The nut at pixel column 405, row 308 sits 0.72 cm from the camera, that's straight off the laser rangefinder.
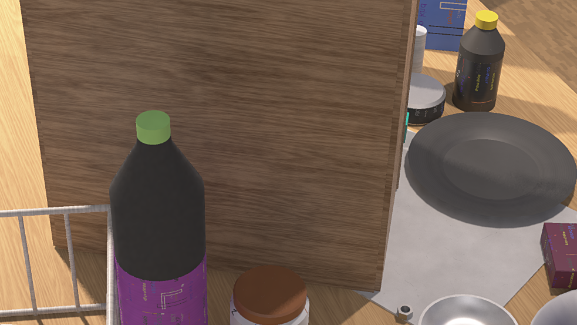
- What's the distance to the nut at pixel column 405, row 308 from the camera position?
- That 0.72 cm doesn't fit this picture. I'd estimate 123.9 cm.
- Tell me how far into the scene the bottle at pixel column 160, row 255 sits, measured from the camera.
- 103.3 cm
